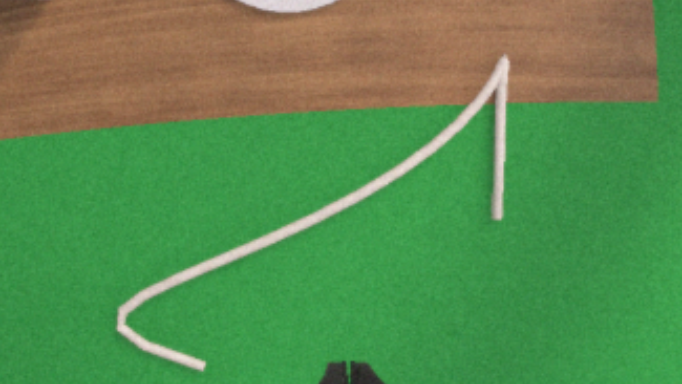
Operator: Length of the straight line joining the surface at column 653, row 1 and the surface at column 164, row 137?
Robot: The direct distance between the surface at column 653, row 1 and the surface at column 164, row 137 works out to 0.271m.
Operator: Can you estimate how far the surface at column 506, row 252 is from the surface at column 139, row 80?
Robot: The vector from the surface at column 139, row 80 to the surface at column 506, row 252 has a length of 0.208m.
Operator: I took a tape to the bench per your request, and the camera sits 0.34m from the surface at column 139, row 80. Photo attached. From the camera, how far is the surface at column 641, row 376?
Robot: Relative to the camera, the surface at column 641, row 376 sits at a depth of 0.373m.
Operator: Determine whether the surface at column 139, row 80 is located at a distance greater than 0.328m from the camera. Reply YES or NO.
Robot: YES
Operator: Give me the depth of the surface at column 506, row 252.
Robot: The distance between the lens and the surface at column 506, row 252 is 0.36m.
